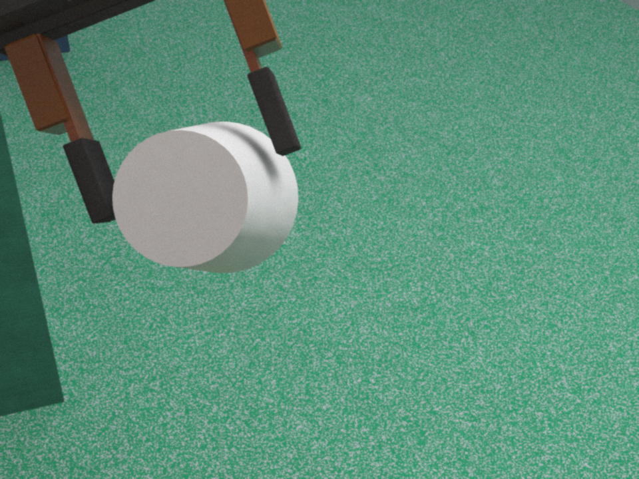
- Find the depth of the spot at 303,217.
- approximately 214.5 centimetres
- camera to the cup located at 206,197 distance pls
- approximately 34.5 centimetres
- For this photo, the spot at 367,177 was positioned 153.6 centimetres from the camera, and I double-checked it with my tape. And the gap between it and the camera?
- 153.6 centimetres
